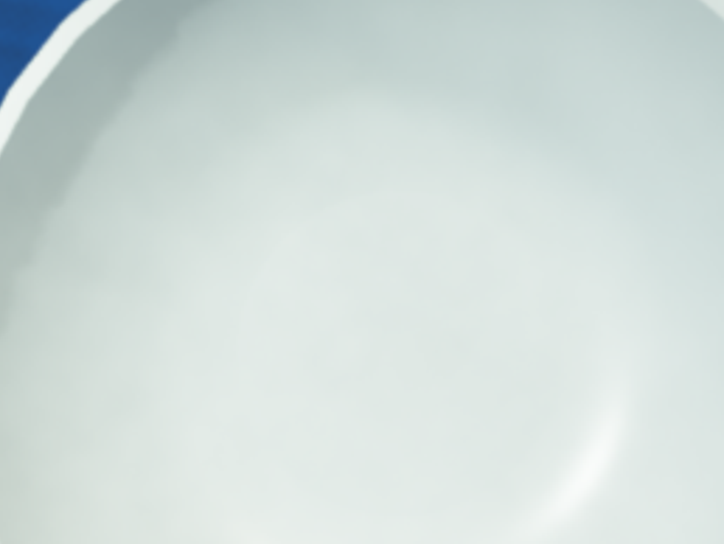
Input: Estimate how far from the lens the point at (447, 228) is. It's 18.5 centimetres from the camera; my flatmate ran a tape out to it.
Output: 18.5 centimetres
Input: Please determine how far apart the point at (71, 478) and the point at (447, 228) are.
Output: 5.9 centimetres
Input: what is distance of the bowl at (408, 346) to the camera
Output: 18.4 centimetres
